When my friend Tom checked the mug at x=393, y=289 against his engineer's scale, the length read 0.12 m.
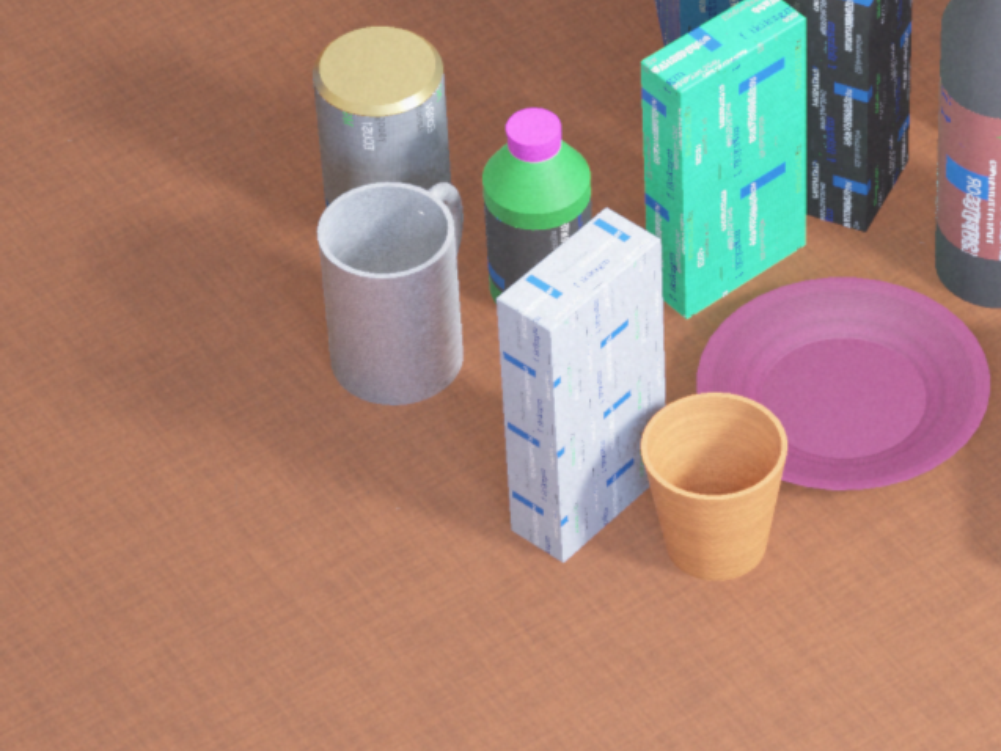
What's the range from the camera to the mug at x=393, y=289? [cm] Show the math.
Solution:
Actual size = 12.0 cm (your figure)
Edges: (390, 183), (390, 404)
Size in pixels = 404 - 183 = 221 px
Focal length ≈ 5080 px
Distance from the camera = focal length · actual size / size in pixels = 5080 · 12.0 / 221 = 275.8 cm
